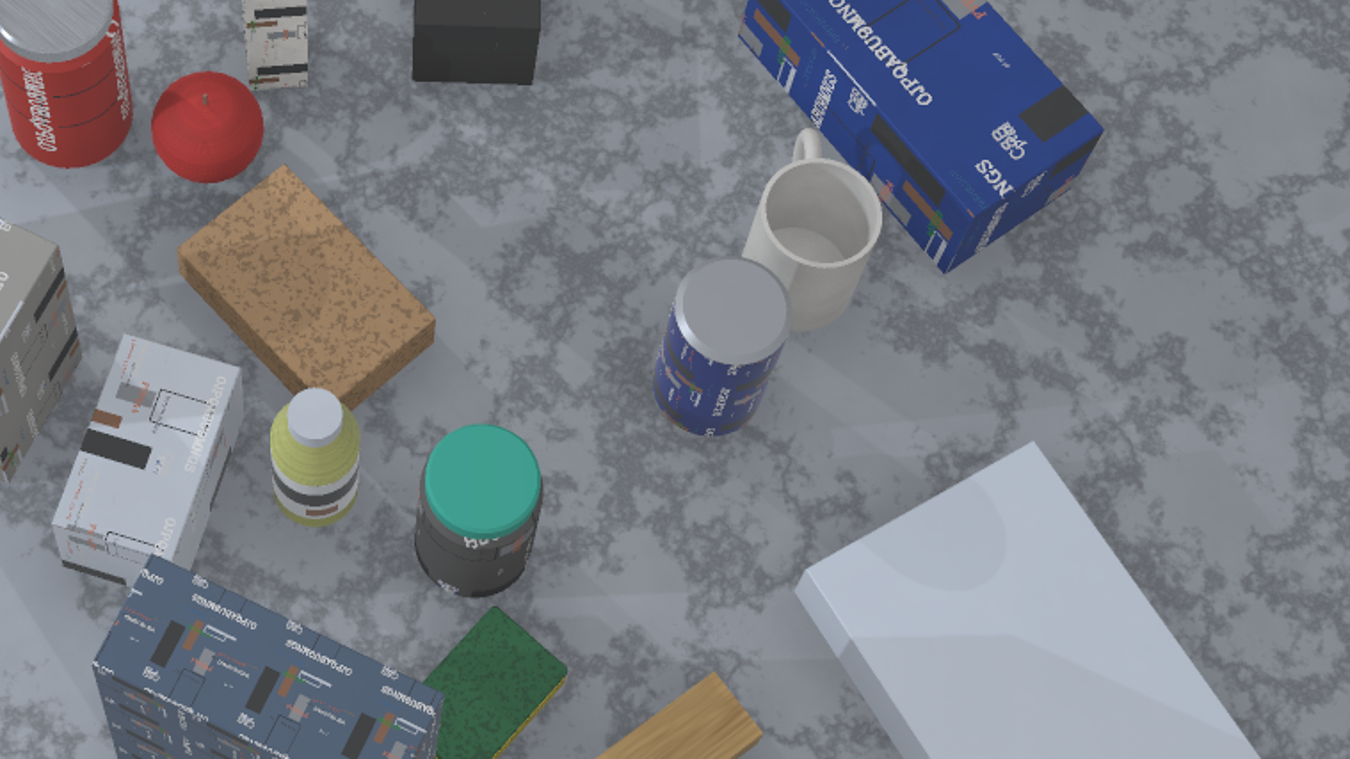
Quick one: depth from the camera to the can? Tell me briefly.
About 1.48 metres.
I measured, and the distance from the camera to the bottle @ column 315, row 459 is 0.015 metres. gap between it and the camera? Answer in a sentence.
0.015 metres can't be right. It looks like about 1.48 metres.
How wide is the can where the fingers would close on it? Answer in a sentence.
It's about 0.06 metres across.
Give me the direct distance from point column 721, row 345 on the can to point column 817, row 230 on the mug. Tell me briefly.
About 0.19 metres.
